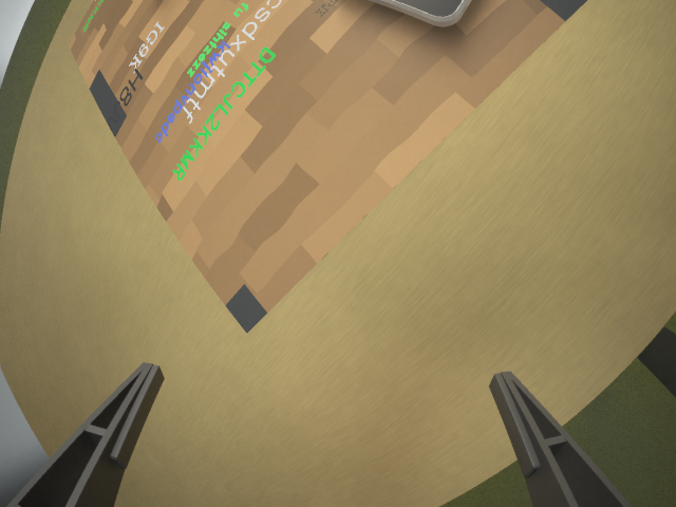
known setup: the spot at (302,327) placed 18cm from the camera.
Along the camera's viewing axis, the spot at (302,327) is 18cm out.
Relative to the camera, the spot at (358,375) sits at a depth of 17.2cm.
